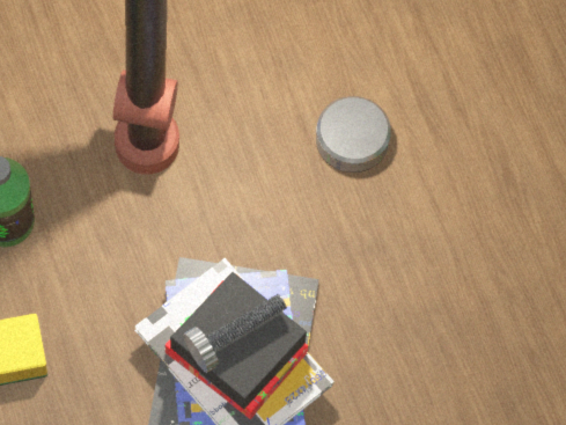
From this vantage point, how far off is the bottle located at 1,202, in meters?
approx. 2.71 m

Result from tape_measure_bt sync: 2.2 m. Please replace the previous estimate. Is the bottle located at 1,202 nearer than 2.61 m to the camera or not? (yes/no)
yes

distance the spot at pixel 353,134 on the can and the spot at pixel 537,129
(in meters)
approx. 0.18 m

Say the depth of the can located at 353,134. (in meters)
approx. 2.31 m

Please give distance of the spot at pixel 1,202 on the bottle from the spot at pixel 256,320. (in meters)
approx. 0.26 m

